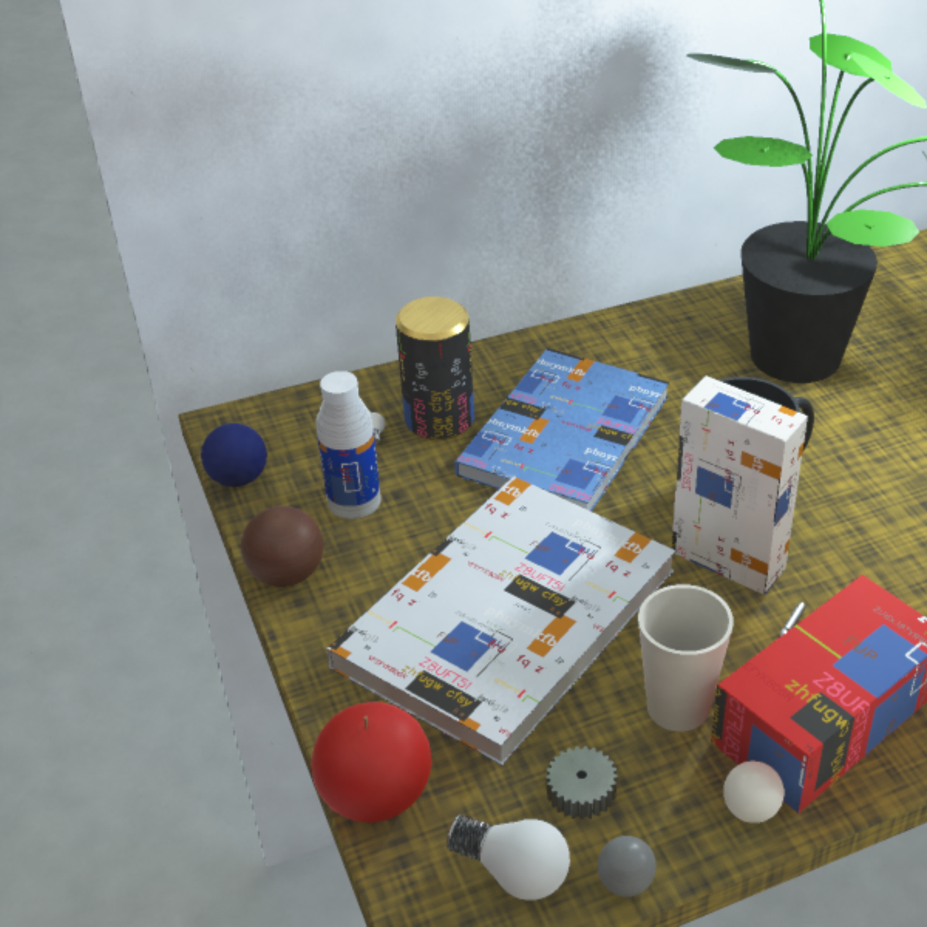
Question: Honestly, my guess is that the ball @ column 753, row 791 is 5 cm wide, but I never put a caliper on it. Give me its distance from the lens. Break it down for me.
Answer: Real size: about 4.1 cm
Edge pixels: (723, 792), (782, 792)
Apparent size = 782 - 723 = 59 px
Focal length: about 1410 px
Depth = focal length * real size / apparent size = 1410 * 4.1 / 59 = 98.0 cm
